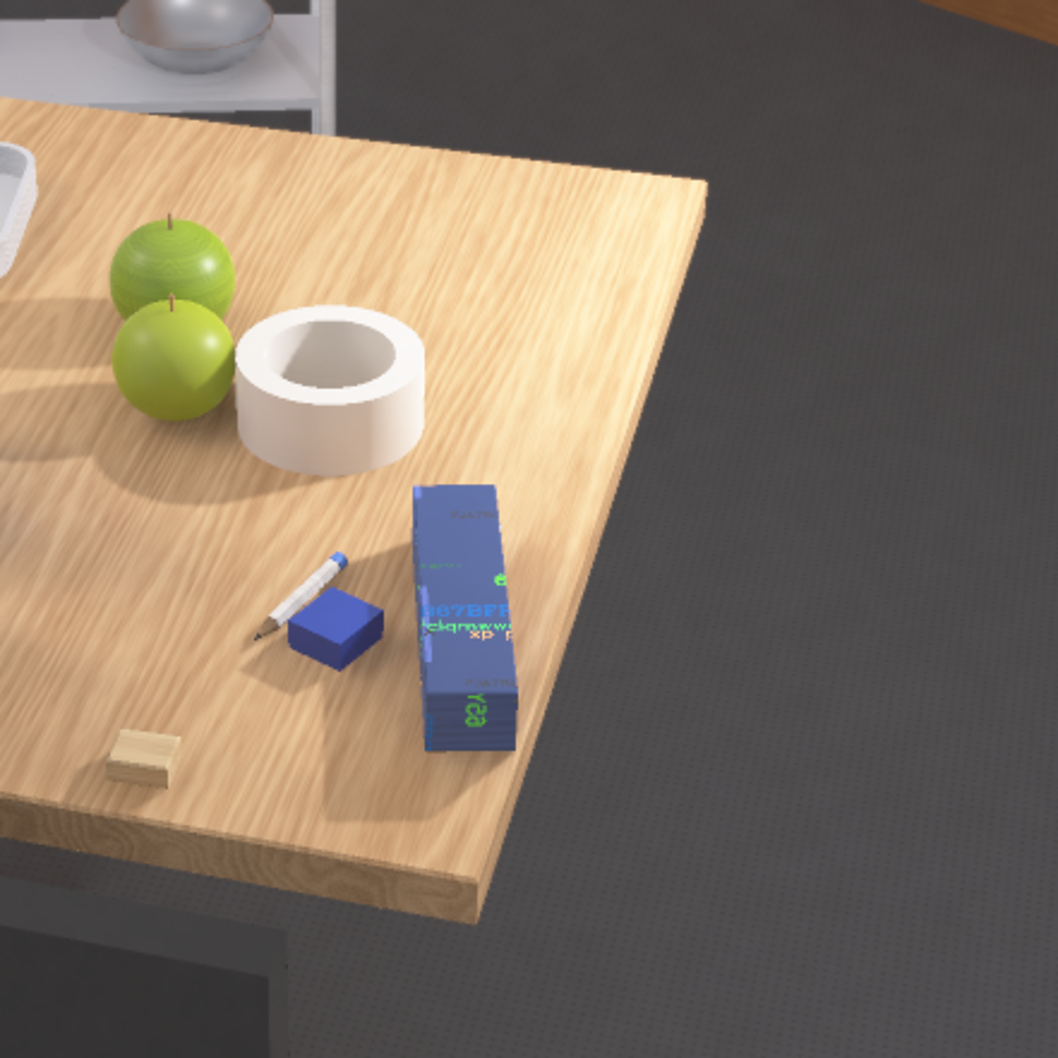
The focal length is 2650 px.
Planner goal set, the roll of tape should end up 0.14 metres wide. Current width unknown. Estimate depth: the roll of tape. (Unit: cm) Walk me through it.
Real size: about 10.5 cm
Opposite edges: (238, 389), (423, 389)
Size in pixels = 423 - 238 = 185 px
Distance = focal length * real size / size in pixels = 2650 * 10.5 / 185 = 150.4 cm
